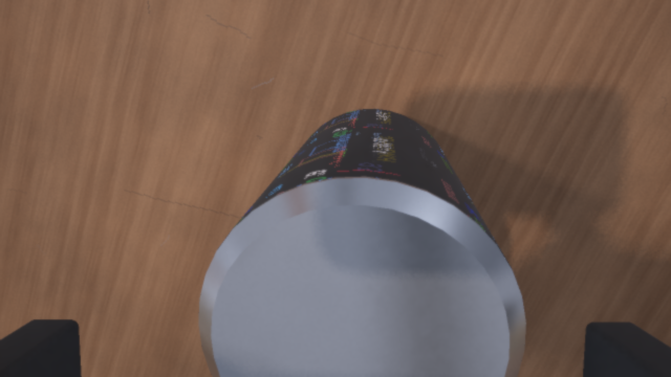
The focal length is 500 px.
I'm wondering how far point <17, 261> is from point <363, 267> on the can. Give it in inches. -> around 8.5 inches
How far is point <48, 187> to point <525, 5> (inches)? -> around 8.6 inches
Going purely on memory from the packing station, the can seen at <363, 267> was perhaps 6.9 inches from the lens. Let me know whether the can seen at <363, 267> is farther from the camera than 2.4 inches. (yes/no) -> yes
